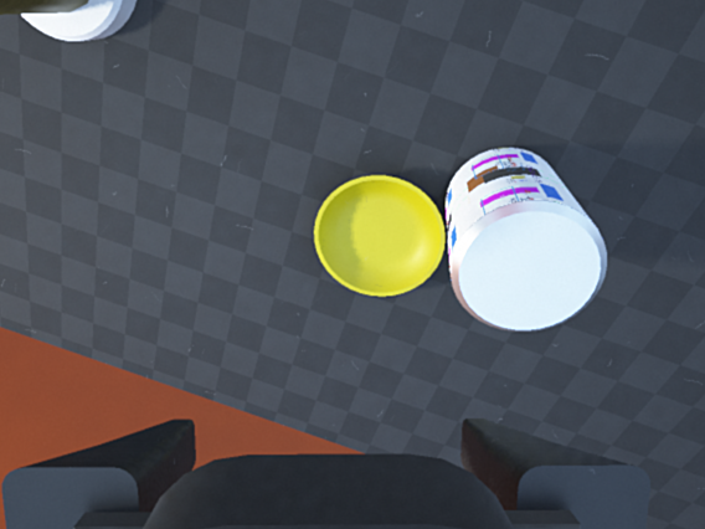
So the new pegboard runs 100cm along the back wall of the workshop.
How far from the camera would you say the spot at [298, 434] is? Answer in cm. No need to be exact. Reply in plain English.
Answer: That's 83cm.
